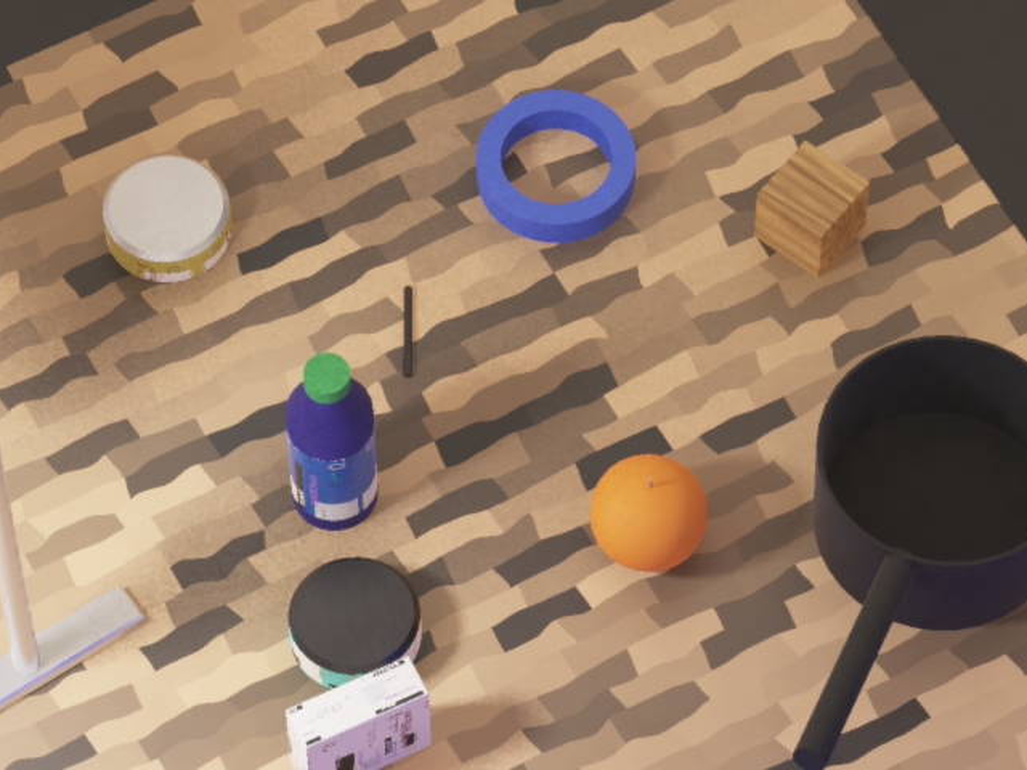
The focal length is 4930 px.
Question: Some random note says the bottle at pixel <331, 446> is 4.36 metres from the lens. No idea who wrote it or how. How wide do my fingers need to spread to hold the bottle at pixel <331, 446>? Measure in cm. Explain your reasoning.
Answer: Distance ≈ 315.3 cm
Edge pixels: (287, 445), (374, 438)
Span in pixels = √((374 - 287)² + (445 - 438)²) = 87 px
Actual span = distance · span in pixels / focal length = 315.3 · 87 / 4930 = 5.6 cm
